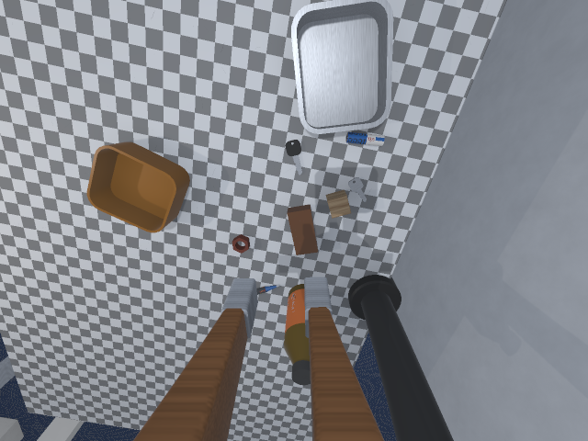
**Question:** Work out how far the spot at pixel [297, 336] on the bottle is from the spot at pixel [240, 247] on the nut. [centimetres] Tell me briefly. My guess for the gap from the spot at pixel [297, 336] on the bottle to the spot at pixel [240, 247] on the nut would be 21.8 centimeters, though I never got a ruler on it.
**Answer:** Straight line: 16.8 centimetres.

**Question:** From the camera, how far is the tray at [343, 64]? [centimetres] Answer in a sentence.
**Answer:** It's roughly 32.7 centimetres from the lens.

